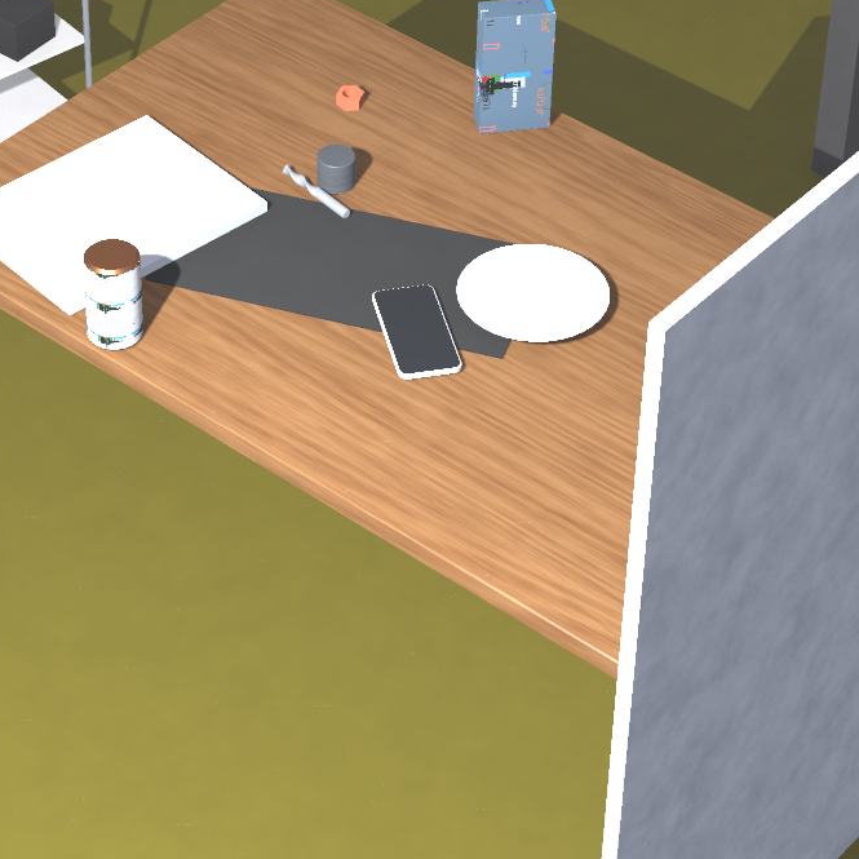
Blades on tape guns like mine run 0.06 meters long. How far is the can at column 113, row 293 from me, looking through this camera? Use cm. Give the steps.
Real span: about 13.2 cm
Edge pixels: (111, 239), (115, 349)
Span in the image = sqrt((115 - 111)^2 + (349 - 239)^2) = 110 px
Focal length: about 3230 px
Distance from the camera = focal length * real span / span in the image = 3230 * 13.2 / 110 = 387.6 cm
